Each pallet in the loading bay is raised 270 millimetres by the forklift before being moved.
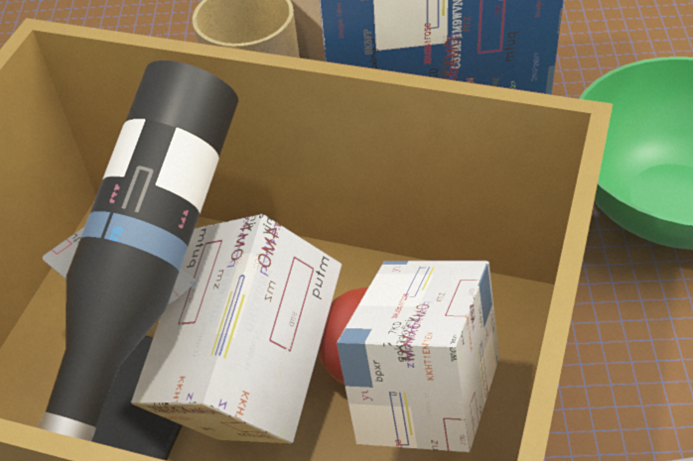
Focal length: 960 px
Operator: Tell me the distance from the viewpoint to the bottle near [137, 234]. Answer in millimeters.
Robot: 541 millimeters
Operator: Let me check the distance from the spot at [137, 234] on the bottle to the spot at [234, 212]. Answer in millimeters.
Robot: 211 millimeters
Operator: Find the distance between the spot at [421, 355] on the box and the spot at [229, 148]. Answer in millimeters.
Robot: 268 millimeters
